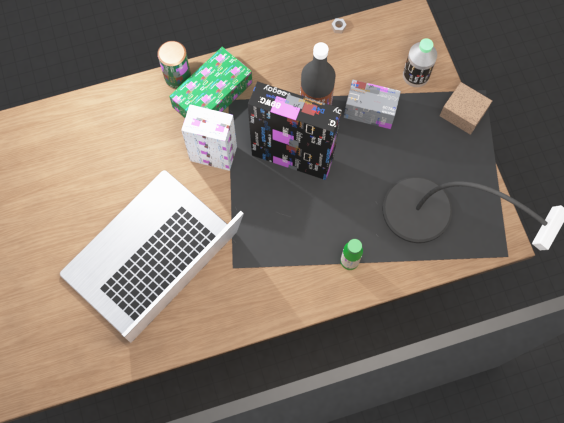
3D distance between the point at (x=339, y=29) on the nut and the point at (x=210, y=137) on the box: 0.5 m
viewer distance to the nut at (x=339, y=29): 2.02 m
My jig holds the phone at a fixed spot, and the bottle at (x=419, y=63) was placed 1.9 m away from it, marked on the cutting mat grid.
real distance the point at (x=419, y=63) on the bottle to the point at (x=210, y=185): 0.57 m
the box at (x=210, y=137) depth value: 1.76 m
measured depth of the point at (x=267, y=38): 2.04 m
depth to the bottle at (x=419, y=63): 1.9 m
